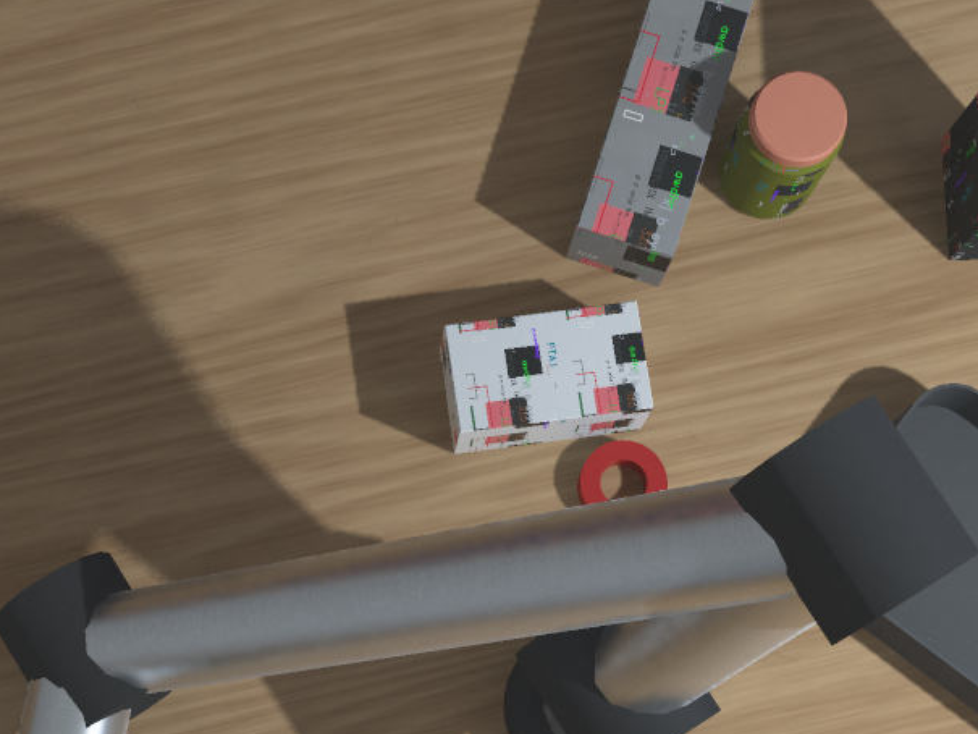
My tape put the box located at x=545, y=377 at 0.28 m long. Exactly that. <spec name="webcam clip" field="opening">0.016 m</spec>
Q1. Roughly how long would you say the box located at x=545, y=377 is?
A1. 0.28 m.

